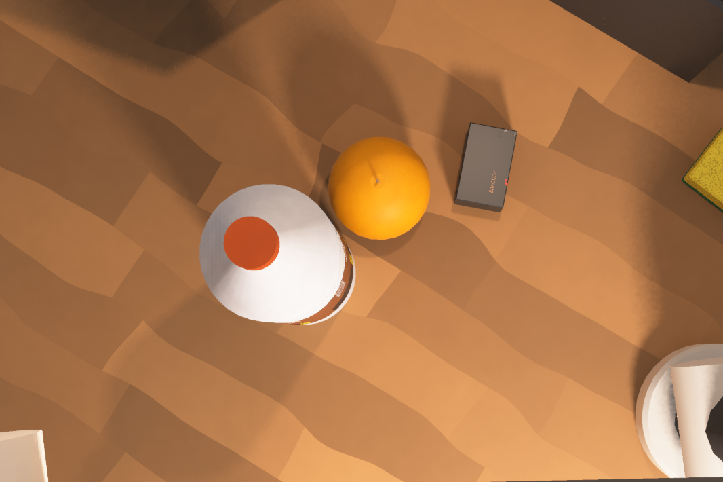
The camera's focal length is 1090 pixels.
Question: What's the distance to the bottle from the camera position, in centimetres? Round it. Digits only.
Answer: 63

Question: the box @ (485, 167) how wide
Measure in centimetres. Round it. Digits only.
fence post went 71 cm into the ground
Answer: 4

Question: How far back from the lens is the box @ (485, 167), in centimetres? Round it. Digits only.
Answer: 90

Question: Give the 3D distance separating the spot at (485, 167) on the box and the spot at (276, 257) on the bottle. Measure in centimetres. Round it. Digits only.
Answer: 31

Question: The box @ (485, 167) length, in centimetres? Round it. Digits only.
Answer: 7

